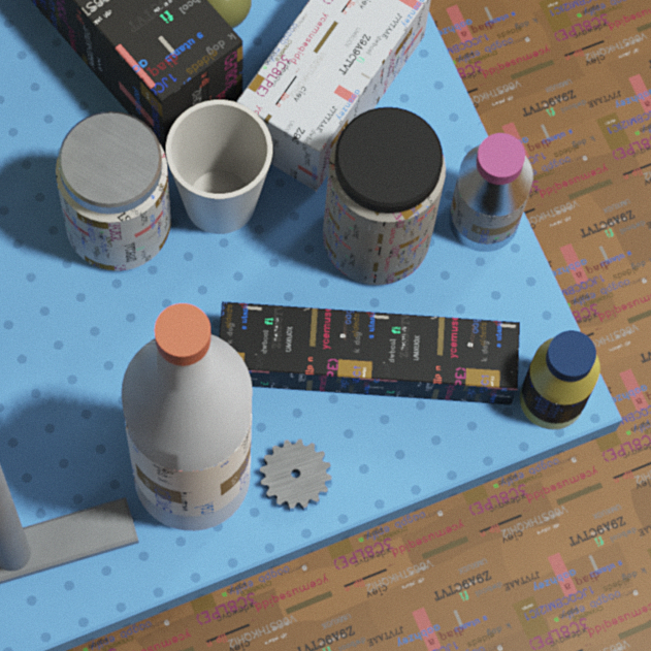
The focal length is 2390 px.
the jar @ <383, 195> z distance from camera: 5 ft
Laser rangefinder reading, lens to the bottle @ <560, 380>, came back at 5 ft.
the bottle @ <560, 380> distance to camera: 5 ft
